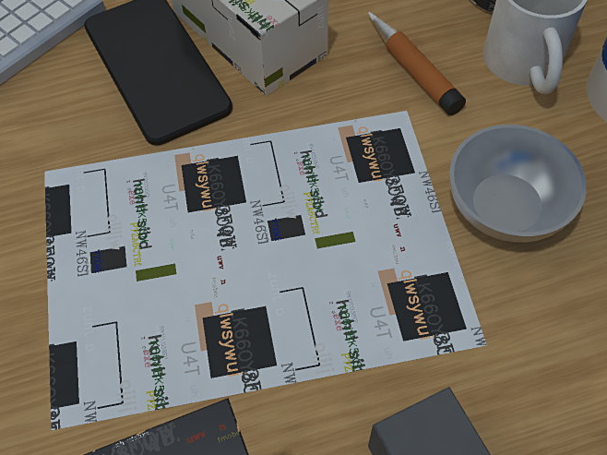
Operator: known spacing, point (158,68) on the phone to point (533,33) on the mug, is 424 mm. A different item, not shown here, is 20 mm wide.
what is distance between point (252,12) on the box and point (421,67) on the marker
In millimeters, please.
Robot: 202
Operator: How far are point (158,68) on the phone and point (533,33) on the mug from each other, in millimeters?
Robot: 424
